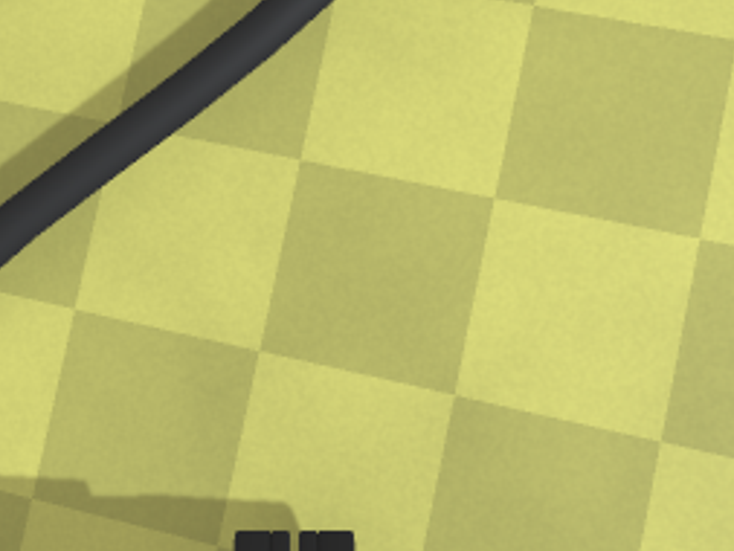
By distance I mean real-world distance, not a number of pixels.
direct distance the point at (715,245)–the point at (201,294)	6 cm.
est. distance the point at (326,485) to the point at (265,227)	3 cm.
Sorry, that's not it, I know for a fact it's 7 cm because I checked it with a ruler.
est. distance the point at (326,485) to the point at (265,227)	7 cm.
